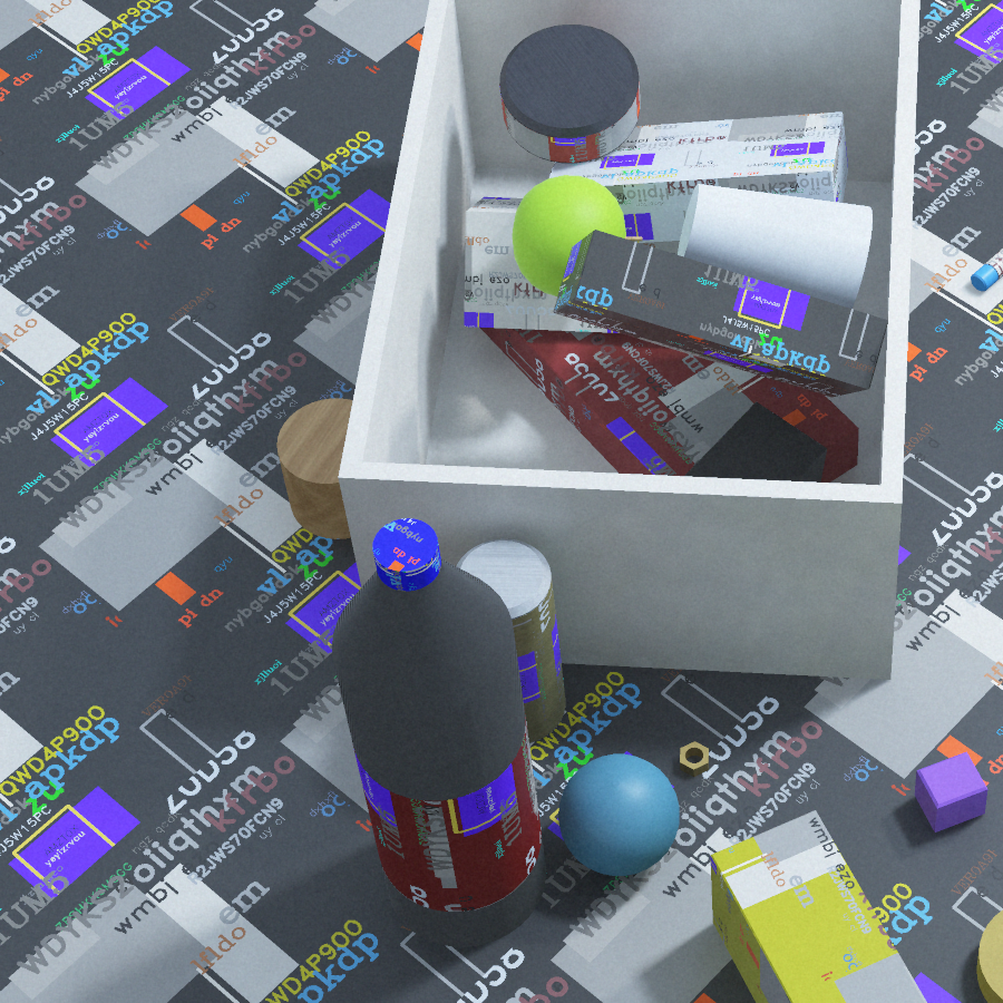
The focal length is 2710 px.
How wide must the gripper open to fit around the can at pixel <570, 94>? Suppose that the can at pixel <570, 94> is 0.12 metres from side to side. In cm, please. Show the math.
Actual size ~ 12.0 cm (given)
Answer: 12.0 cm
